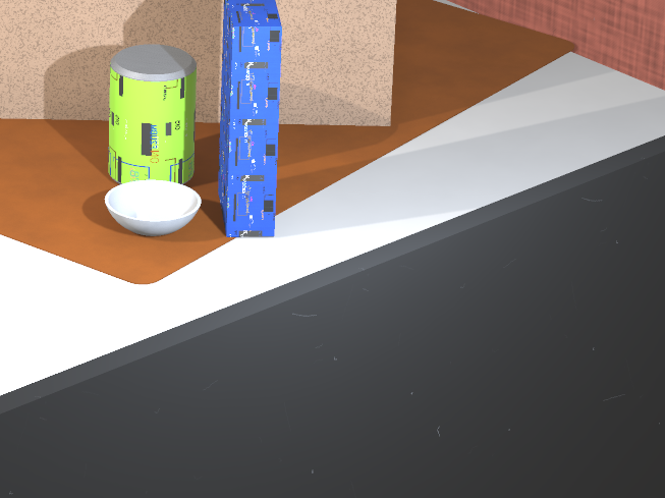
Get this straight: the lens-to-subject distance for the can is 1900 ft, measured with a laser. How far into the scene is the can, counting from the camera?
It looks closer to 10.3 ft, so I'd double-check that 1900 ft.
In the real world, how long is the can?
I'd say 0.4 ft.
